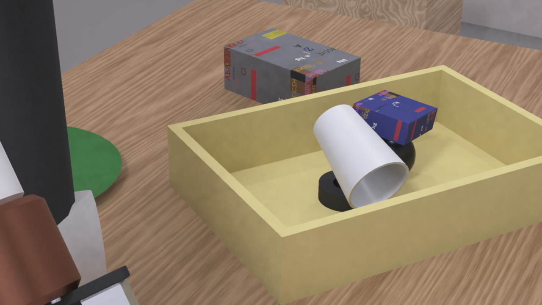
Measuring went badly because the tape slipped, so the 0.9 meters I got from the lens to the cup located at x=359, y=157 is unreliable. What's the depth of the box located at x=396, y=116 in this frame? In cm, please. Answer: About 109.1 cm.
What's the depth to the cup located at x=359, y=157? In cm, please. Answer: About 102.4 cm.
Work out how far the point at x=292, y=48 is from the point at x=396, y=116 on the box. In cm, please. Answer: About 28.9 cm.
